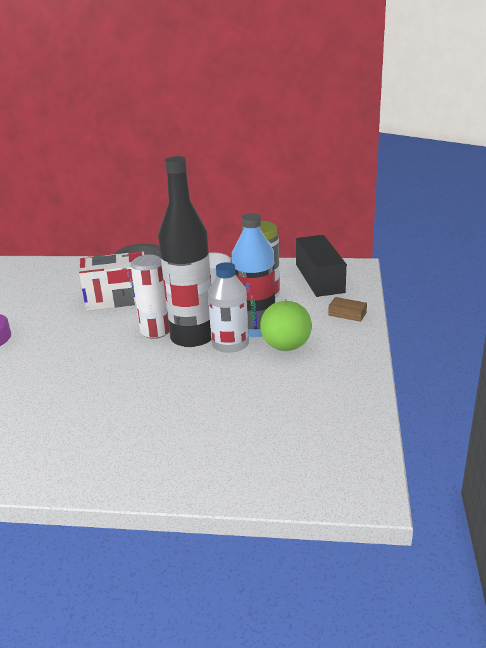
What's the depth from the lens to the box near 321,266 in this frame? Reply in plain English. The depth at the box near 321,266 is 1.218 m.
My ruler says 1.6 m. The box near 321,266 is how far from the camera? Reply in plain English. The camera is separated from the box near 321,266 by 1.6 m.
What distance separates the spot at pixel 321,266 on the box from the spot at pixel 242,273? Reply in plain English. A string stretched from the spot at pixel 321,266 on the box to the spot at pixel 242,273 would measure 0.262 m.
